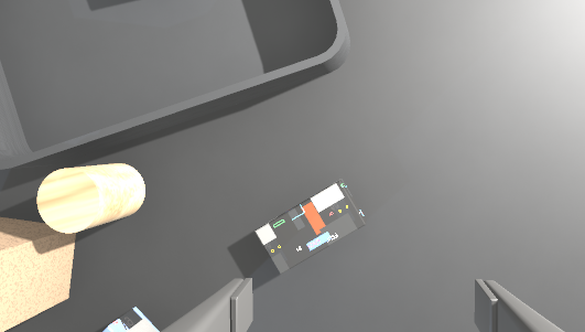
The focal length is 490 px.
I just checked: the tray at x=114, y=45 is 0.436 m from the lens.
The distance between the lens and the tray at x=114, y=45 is 0.436 m.
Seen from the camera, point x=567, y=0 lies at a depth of 0.371 m.
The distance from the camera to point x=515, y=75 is 0.382 m.
